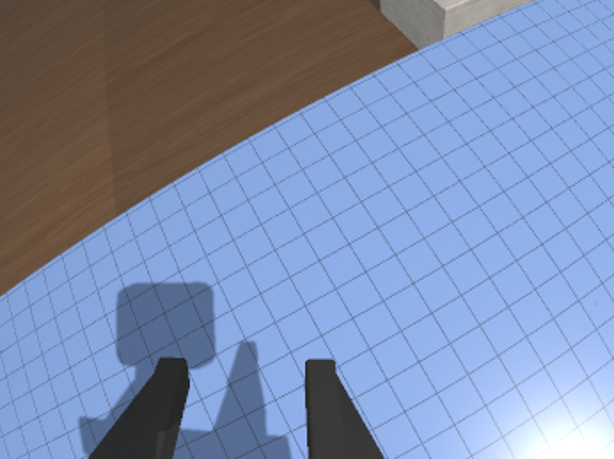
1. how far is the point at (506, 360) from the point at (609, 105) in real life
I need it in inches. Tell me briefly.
Estimated: 6.9 inches.
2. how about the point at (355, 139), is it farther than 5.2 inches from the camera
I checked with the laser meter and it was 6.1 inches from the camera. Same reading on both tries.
yes
